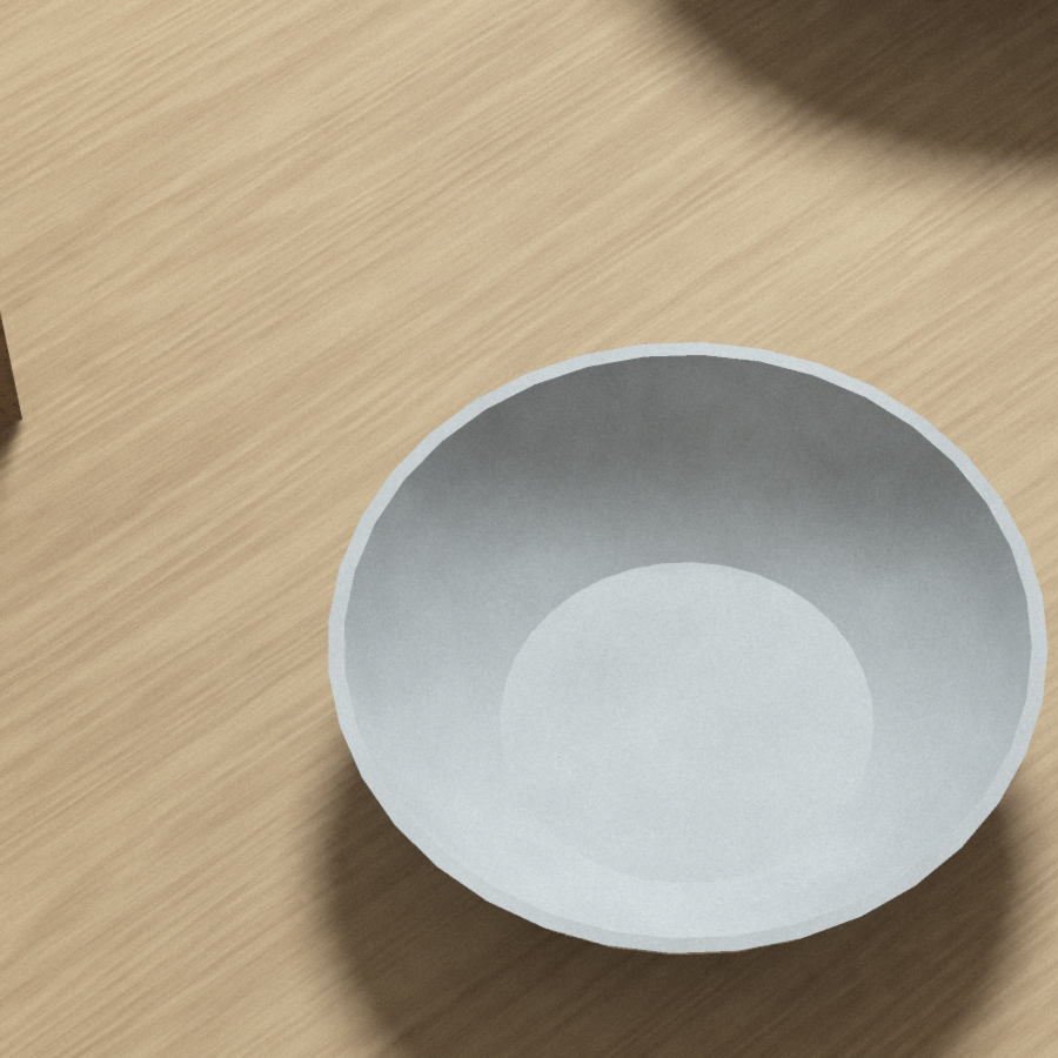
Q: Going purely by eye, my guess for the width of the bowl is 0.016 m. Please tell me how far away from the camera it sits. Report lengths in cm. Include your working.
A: Actual size ≈ 13.4 cm
Opposite edges: (329, 648), (1046, 648)
Size in pixels = 1046 − 329 = 717 px
Focal length ≈ 4450 px
Depth = focal length × actual size / size in pixels = 4450 × 13.4 / 717 = 83.2 cm
